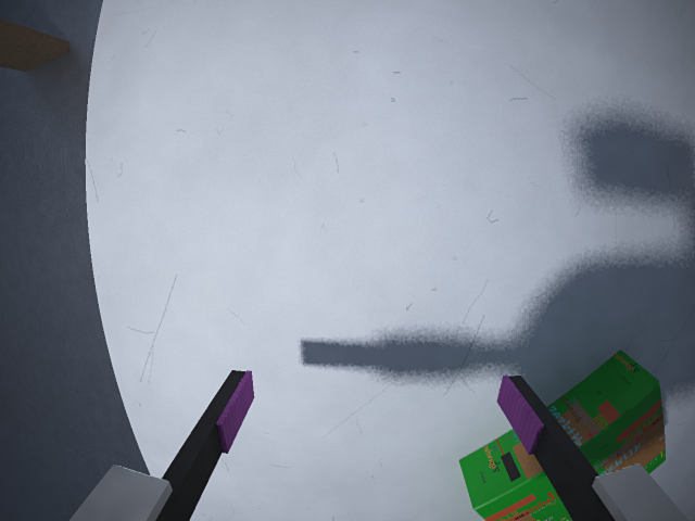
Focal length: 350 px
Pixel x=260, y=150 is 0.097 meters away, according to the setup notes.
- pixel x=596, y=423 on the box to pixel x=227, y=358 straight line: 0.133 meters
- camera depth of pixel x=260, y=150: 0.097 meters
